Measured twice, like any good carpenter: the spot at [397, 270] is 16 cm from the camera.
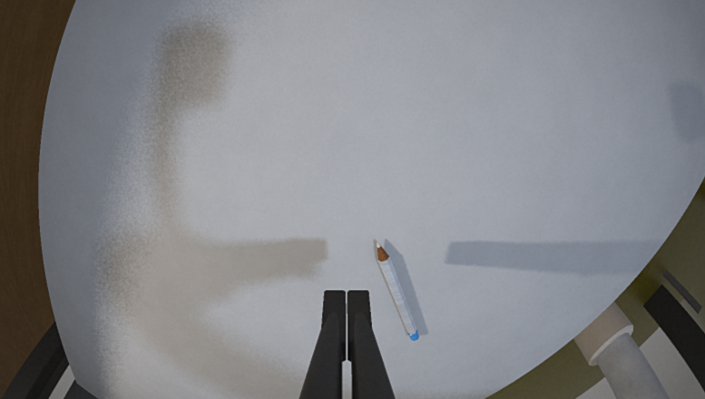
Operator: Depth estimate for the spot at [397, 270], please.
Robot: 16 cm.
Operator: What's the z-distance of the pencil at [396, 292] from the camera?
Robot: About 15.9 cm.
